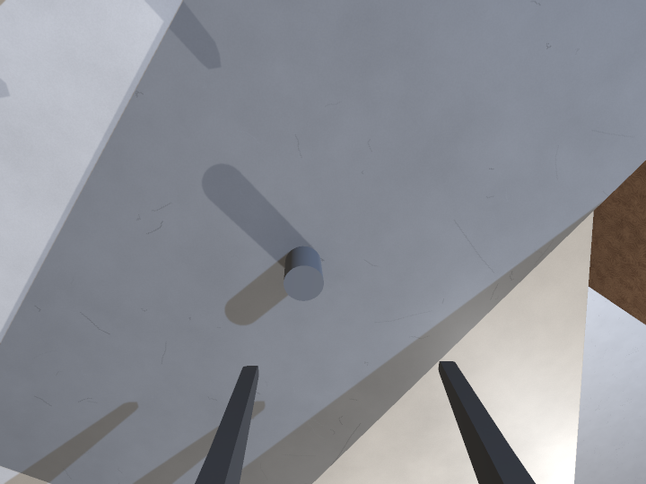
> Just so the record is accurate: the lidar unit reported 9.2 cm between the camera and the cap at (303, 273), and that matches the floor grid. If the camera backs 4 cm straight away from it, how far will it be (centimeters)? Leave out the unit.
13.2
